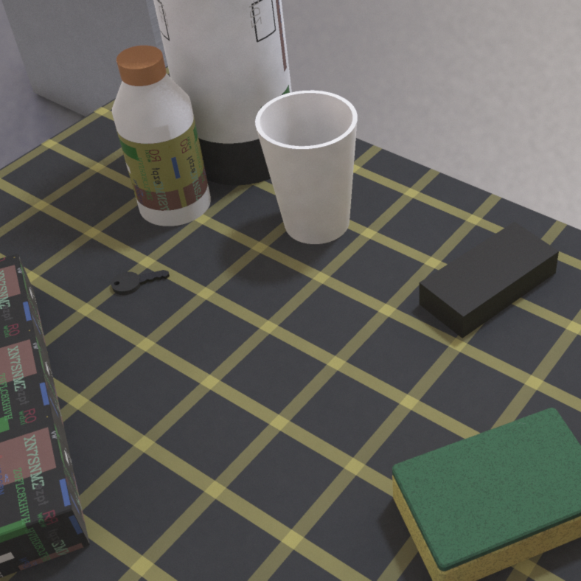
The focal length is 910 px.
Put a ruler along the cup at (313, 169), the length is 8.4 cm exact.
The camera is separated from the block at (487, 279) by 48.1 cm.
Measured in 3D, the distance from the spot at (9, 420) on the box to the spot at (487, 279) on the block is 23.9 cm.
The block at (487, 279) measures 3.7 cm across.
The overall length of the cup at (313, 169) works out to 8.4 cm.
